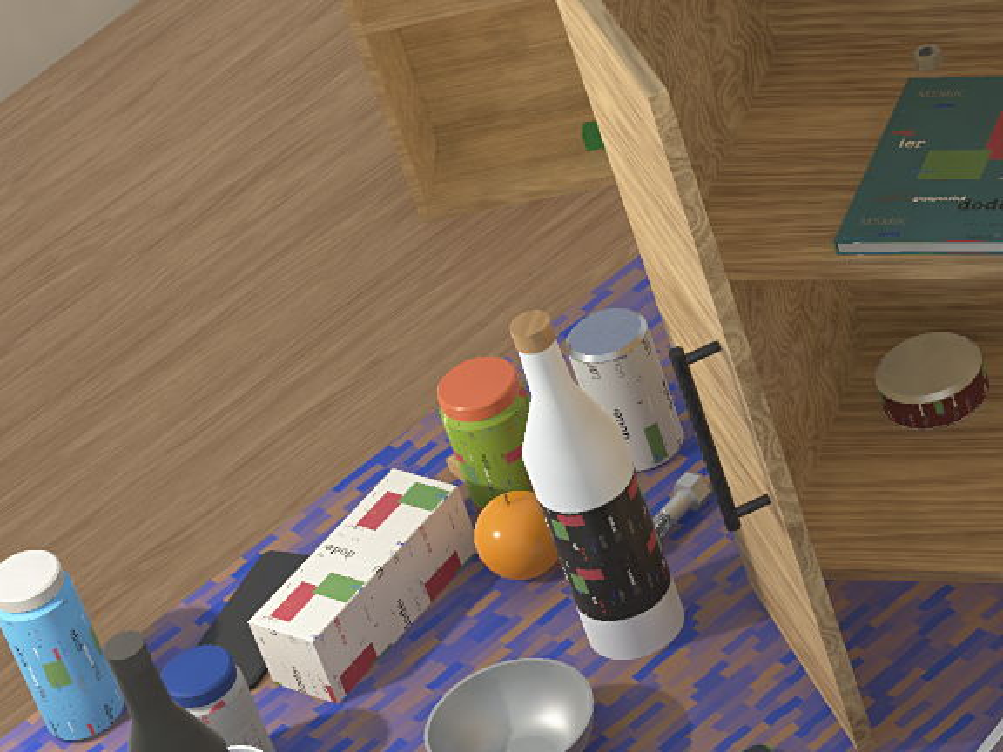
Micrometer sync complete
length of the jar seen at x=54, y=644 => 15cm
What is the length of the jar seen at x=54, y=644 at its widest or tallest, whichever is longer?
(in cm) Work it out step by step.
Actual size ≈ 15.0 cm (given)
No estimate is needed, so the answer is 15.0 cm.
